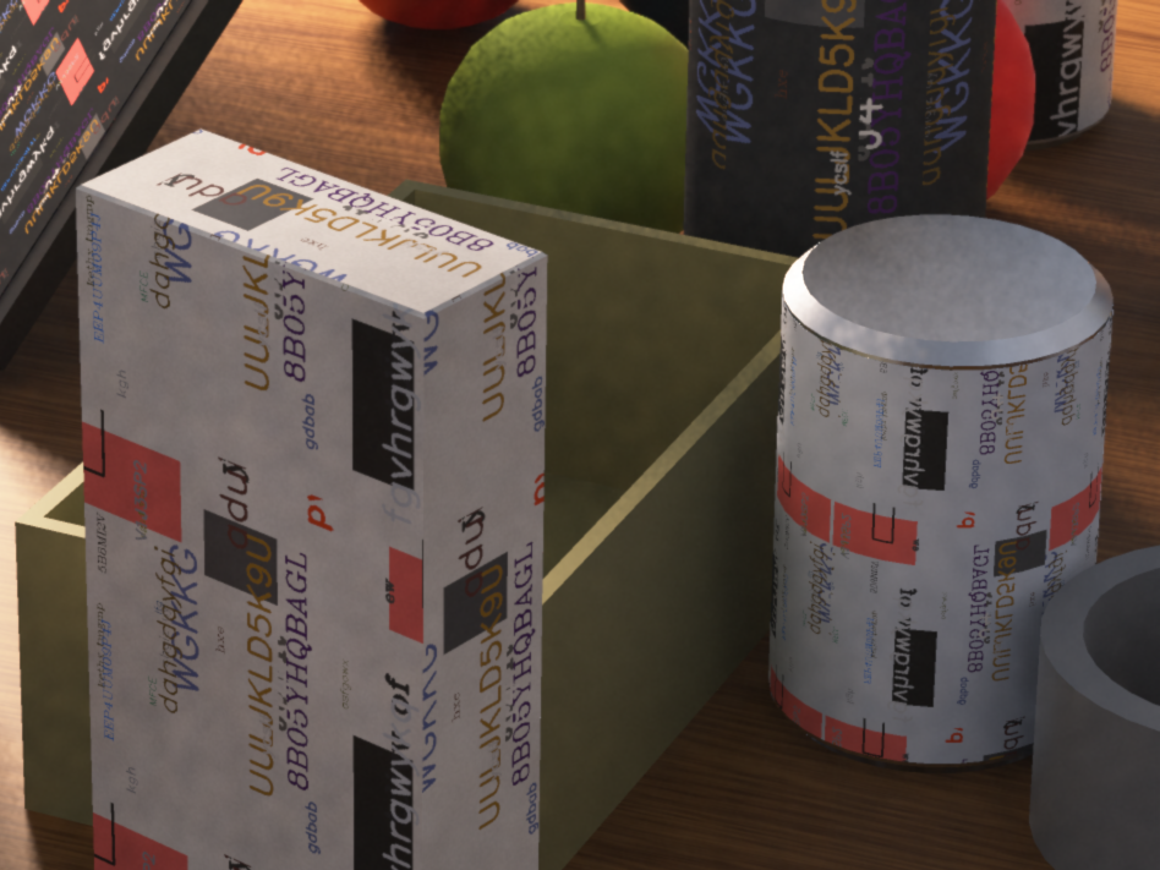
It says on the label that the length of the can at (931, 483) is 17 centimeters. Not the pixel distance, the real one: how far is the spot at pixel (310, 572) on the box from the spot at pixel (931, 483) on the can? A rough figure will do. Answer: Straight line: 23 centimeters.
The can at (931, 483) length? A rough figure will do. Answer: 17 centimeters end to end.
